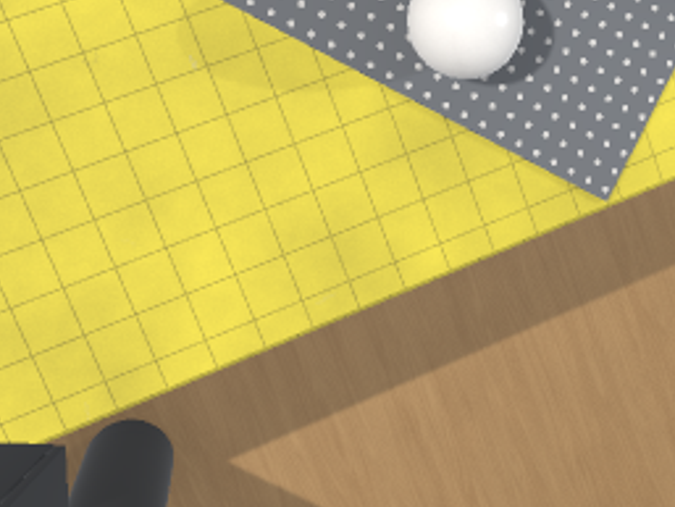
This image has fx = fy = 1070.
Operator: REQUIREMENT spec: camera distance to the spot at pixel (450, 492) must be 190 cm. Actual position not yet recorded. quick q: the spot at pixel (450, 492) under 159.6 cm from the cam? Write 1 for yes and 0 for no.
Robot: 1
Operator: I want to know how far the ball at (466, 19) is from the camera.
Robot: 36.7 cm.
